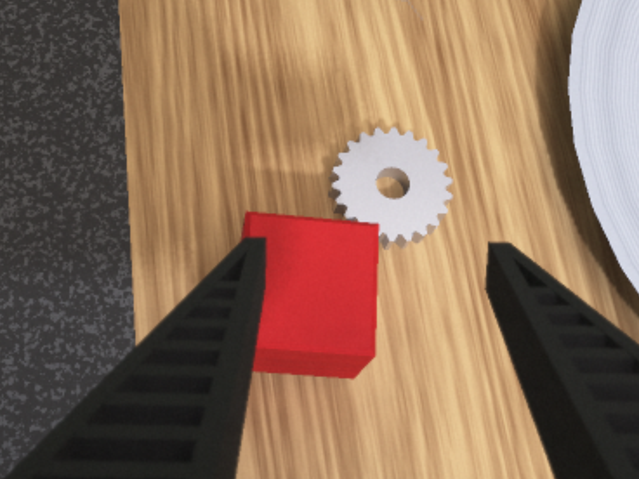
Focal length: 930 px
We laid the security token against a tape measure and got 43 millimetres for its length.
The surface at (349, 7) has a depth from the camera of 279 millimetres.
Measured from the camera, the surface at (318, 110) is 267 millimetres away.
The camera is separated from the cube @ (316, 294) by 216 millimetres.
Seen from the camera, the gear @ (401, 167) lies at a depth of 256 millimetres.
